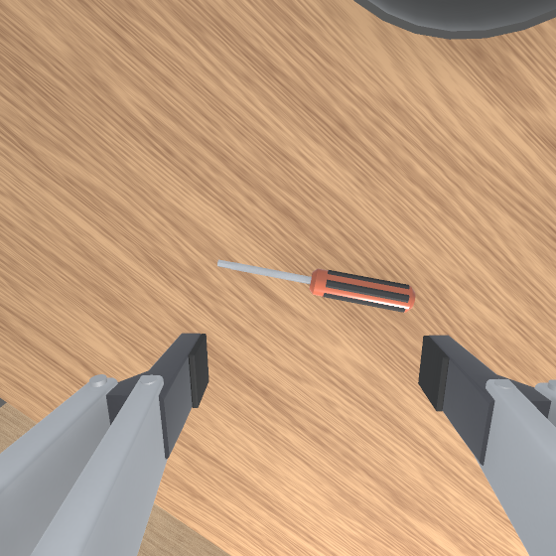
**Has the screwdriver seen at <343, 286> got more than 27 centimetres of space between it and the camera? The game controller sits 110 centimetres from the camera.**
No

